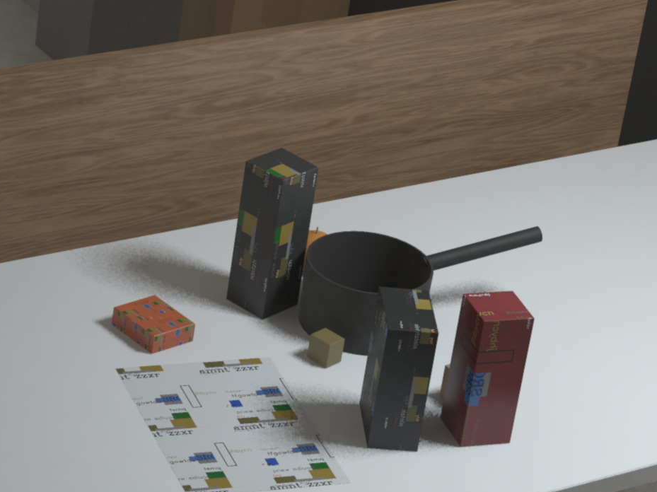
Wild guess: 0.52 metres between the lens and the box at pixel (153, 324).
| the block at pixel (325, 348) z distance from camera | 3.92 metres |
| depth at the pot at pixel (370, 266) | 4.1 metres |
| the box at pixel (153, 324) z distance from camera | 3.92 metres |
